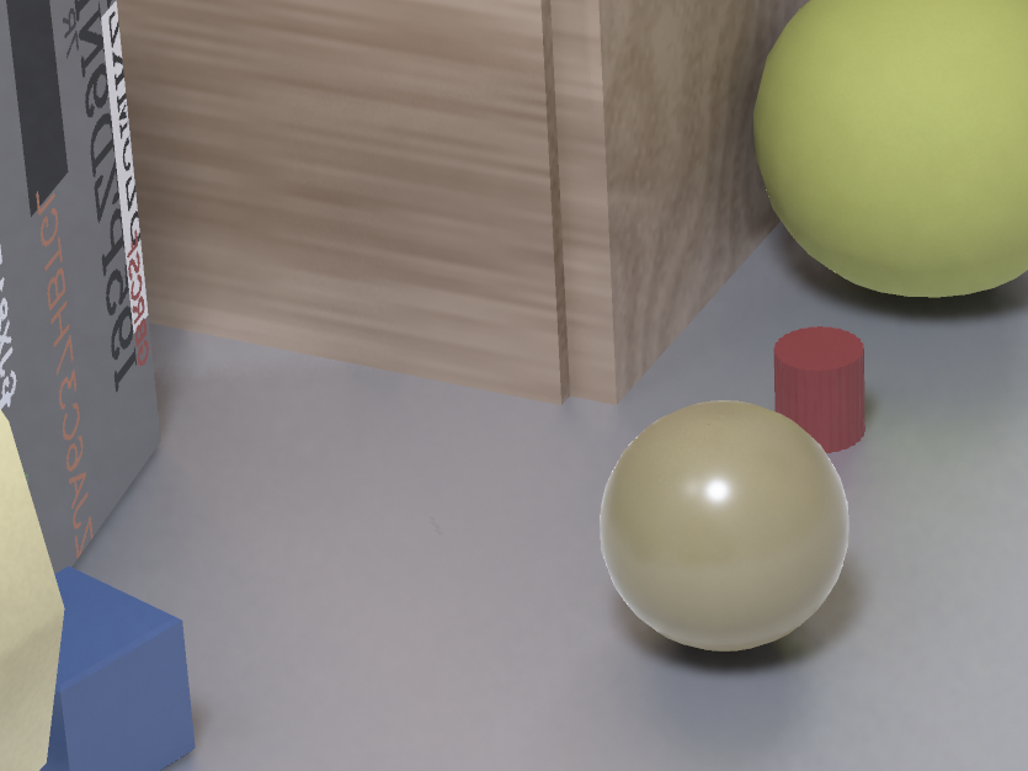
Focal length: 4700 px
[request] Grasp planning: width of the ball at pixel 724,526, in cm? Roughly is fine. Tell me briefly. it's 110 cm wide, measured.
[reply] About 4 cm, going by the photo. Is 110 cm a typo?
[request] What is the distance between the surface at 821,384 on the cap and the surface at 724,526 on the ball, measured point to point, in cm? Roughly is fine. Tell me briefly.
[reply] Roughly 8 cm.
